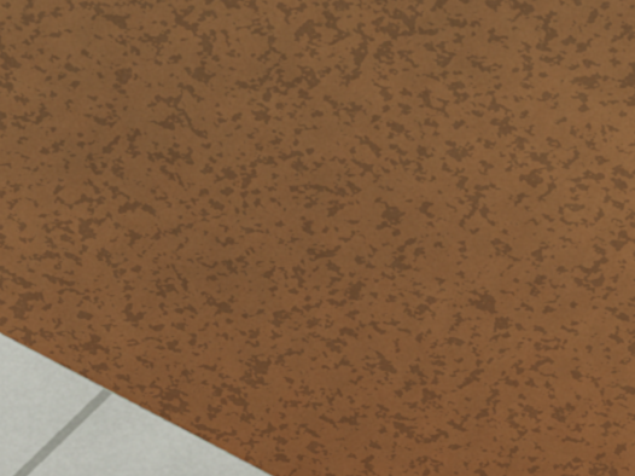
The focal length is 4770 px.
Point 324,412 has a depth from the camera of 87 cm.
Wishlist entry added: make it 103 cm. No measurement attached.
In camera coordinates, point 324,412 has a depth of 87 cm.
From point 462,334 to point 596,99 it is 6 cm.
